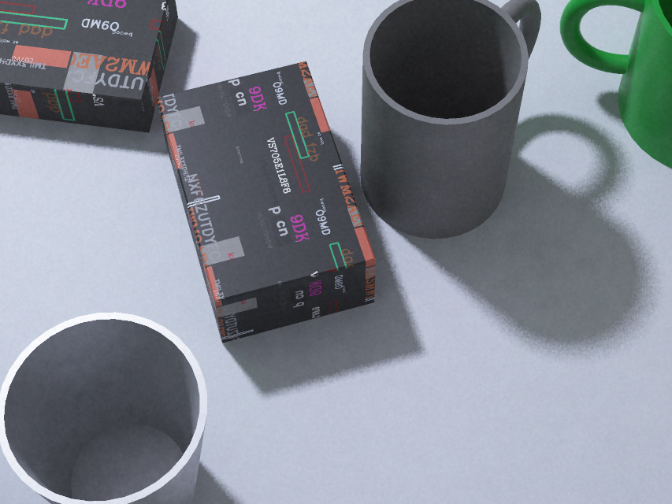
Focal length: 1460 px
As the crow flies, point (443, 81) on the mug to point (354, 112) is 56 mm.
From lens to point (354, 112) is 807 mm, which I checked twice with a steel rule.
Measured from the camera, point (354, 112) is 807 mm away.
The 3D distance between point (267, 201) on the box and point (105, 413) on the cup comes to 131 mm.
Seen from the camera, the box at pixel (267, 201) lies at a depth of 724 mm.
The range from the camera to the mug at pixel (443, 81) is 772 mm.
